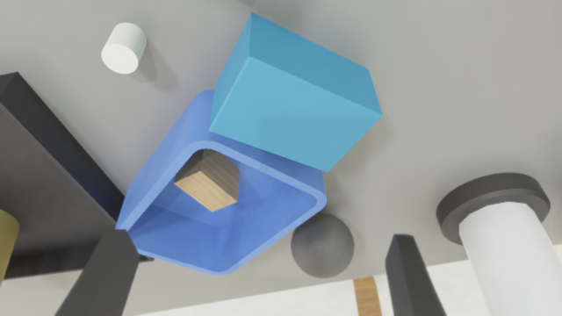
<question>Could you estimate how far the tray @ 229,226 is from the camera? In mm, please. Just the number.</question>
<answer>362</answer>
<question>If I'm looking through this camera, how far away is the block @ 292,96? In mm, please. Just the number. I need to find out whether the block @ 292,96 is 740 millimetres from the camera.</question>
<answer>196</answer>
